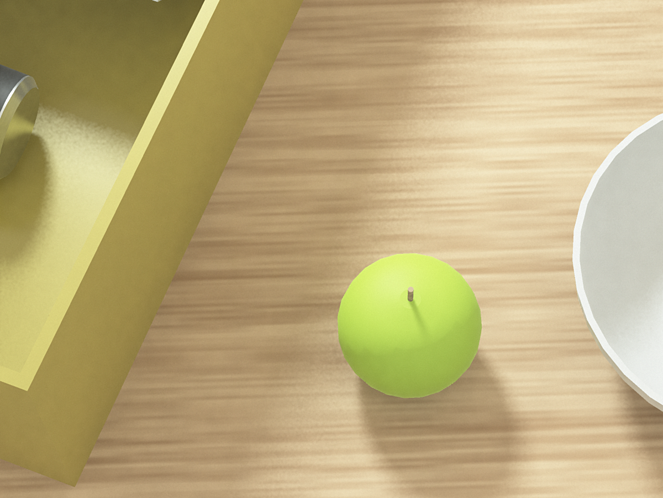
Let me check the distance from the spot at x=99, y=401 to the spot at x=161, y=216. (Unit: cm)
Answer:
8.5
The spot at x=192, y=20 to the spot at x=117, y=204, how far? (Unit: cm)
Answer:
19.9
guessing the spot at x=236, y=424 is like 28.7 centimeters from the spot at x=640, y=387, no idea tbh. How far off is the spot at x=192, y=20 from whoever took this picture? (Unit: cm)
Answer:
90.3
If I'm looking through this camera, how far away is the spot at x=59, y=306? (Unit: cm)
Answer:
71.1
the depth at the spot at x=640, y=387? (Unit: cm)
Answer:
76.6
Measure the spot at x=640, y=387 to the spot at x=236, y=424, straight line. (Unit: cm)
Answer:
18.1
